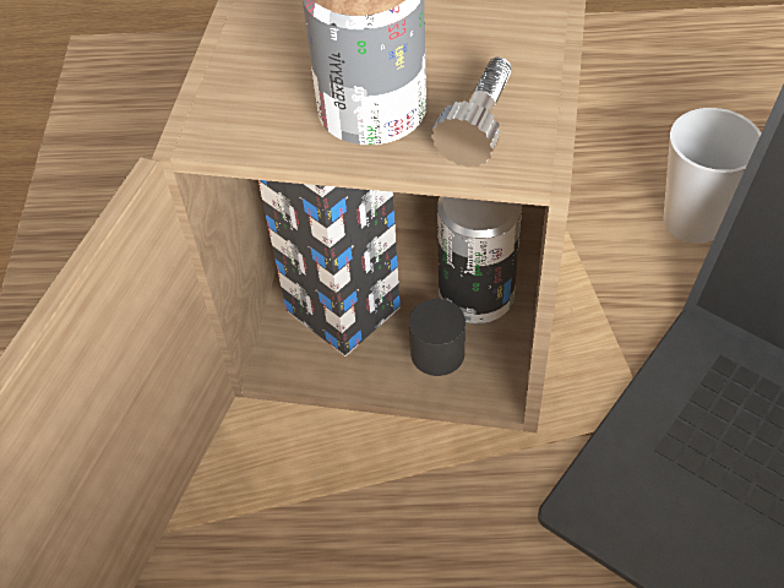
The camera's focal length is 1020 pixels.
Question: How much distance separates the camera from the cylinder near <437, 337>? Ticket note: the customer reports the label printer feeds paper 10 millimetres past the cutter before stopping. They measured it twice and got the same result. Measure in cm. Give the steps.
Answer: True size ≈ 4.4 cm
Endpoints: (409, 337), (464, 337)
Apparent size = 464 - 409 = 55 px
Distance from the camera = focal length * true size / apparent size = 1020 * 4.4 / 55 = 81.6 cm
